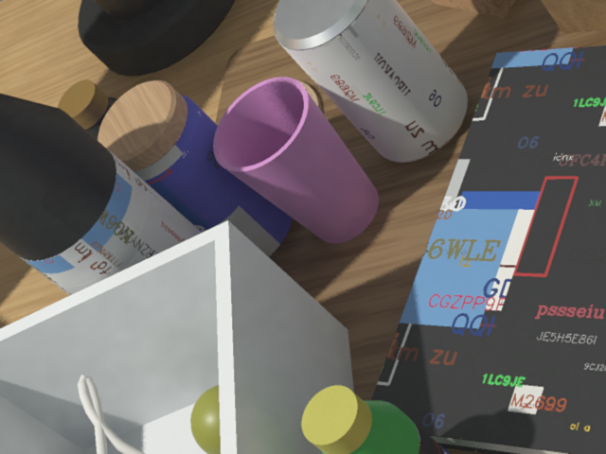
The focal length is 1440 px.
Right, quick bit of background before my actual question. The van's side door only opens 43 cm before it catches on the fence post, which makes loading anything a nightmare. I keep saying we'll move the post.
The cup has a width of 5.7 cm.
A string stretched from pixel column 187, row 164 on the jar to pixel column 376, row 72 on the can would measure 12.1 cm.
